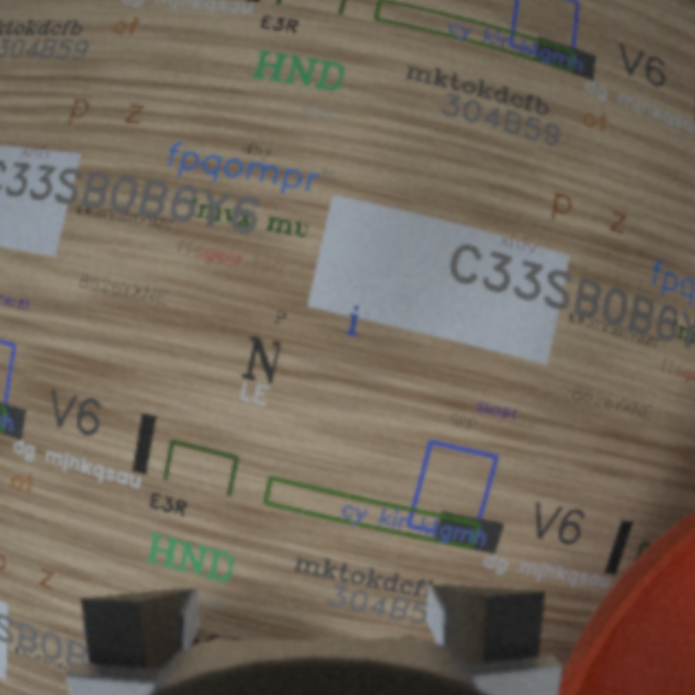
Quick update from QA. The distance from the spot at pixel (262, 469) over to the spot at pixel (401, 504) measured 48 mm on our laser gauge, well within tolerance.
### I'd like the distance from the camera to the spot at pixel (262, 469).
198 mm

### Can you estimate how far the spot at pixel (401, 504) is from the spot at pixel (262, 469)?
48 mm

